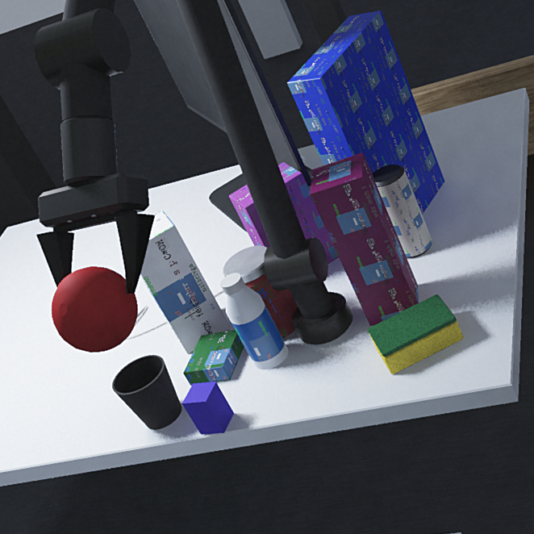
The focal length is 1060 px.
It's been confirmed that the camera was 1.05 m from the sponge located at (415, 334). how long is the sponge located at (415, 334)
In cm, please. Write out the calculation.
Depth = 105.0 cm (your figure)
Endpoints: (379, 352), (453, 314)
Span in the image = sqrt((453 - 379)**2 + (352 - 314)**2) = 83 px
Physical span = depth * span in the image / focal length = 105.0 * 83 / 1060 = 8.2 cm
